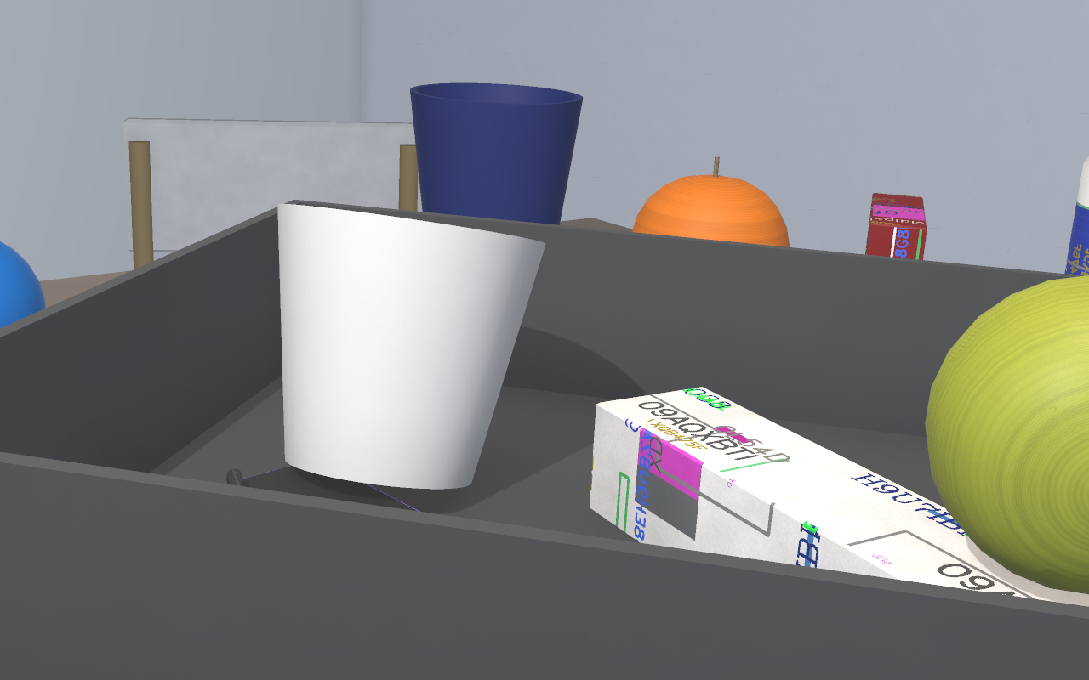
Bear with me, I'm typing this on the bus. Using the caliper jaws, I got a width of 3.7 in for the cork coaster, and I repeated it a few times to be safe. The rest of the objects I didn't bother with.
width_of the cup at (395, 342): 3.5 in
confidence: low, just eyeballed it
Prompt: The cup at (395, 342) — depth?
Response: 16.5 in

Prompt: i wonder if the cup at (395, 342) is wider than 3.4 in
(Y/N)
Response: N

